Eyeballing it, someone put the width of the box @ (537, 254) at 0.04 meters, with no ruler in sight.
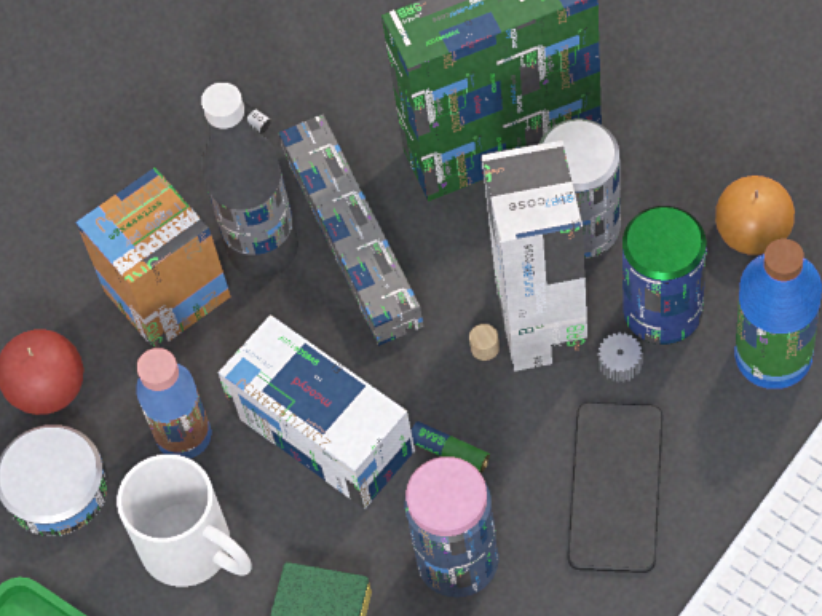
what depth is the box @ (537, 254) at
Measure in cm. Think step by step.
Real size ≈ 6.9 cm
Edge pixels: (493, 260), (584, 250)
Apparent size = √((584 - 493)² + (260 - 250)²) = 92 px
Focal length ≈ 2610 px
Depth = focal length · real size / apparent size = 2610 · 6.9 / 92 = 195.8 cm
